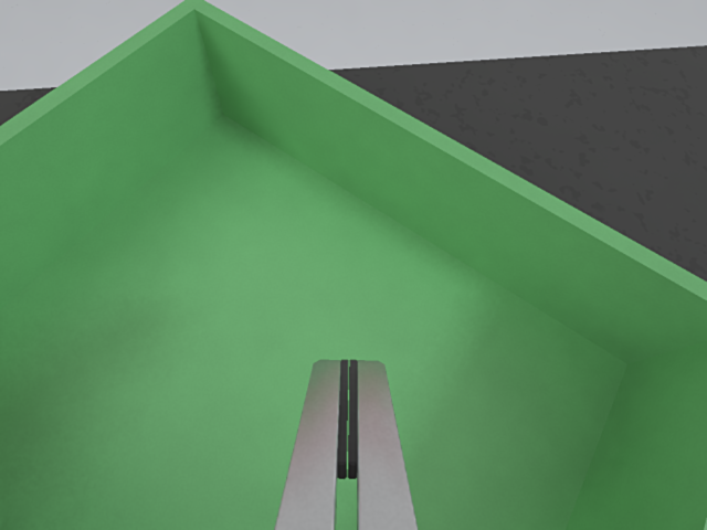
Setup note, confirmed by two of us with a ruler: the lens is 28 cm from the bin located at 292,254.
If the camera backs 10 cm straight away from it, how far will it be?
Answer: 38 cm
